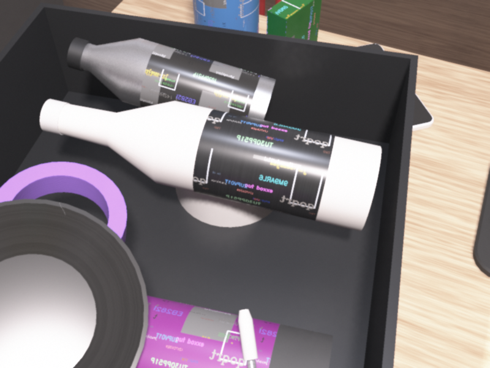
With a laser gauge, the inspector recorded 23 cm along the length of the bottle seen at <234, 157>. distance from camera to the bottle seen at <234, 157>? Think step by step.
Actual span = 23.0 cm (as stated)
Endpoints: (41, 112), (374, 189)
Span in the image = sqrt((374 - 41)**2 + (189 - 112)**2) = 342 px
Focal length ~ 600 px
Distance from the camera = focal length * actual span / span in the image = 600 * 23.0 / 342 = 40.4 cm
